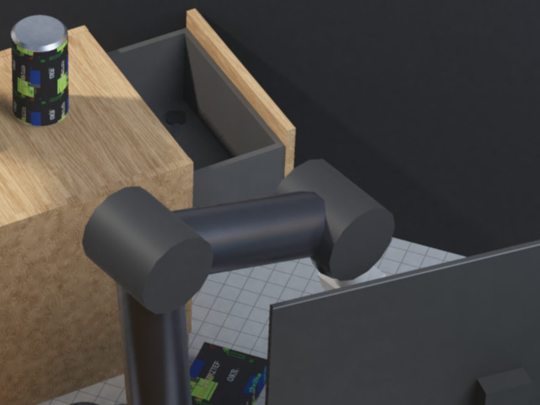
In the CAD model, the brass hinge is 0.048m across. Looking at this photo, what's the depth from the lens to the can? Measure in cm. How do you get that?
Real size ≈ 6.5 cm
Edges: (12, 71), (68, 71)
Apparent size = 68 − 12 = 56 px
Focal length ≈ 3210 px
Depth = focal length × real size ÷ apparent size = 3210 × 6.5 ÷ 56 = 372.6 cm
